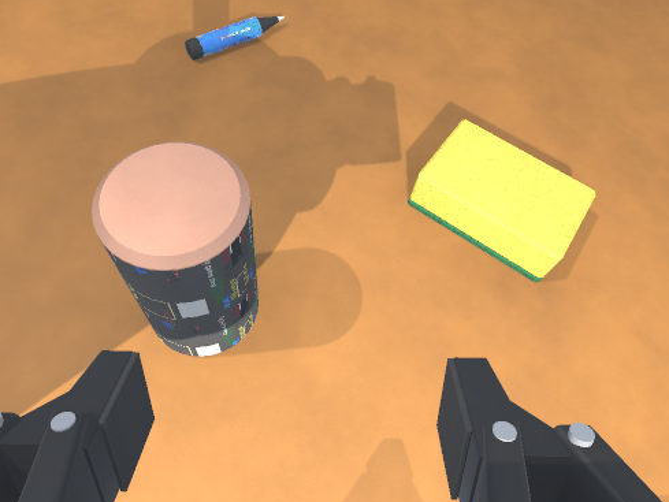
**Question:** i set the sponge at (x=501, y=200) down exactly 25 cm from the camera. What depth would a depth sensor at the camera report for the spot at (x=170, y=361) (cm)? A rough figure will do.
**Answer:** Approx. 22 cm

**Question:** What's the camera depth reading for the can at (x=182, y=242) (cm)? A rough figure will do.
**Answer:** Approx. 15 cm

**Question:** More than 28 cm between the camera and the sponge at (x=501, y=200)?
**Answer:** No

